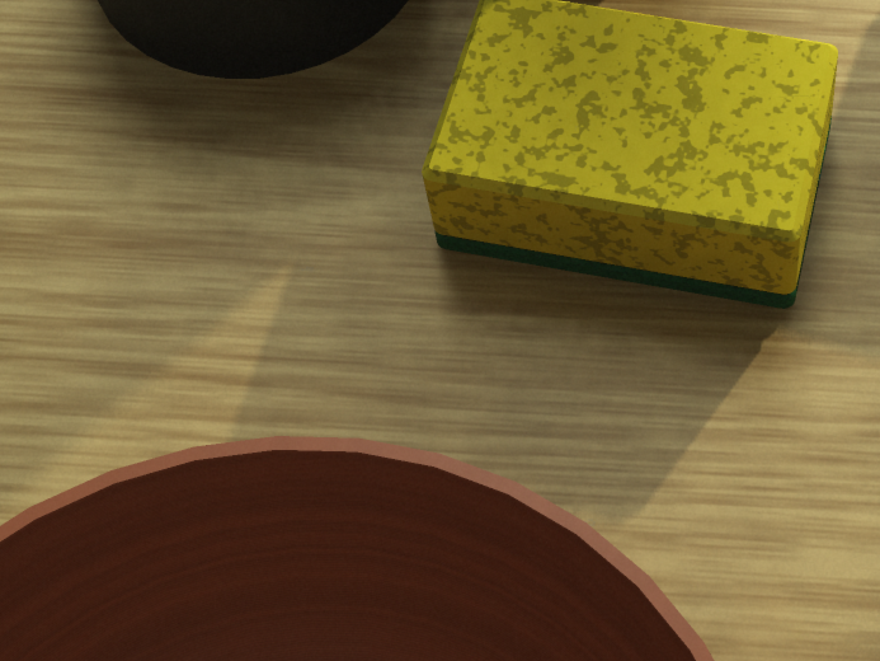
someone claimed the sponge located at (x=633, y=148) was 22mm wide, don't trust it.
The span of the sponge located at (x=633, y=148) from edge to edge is 66mm.
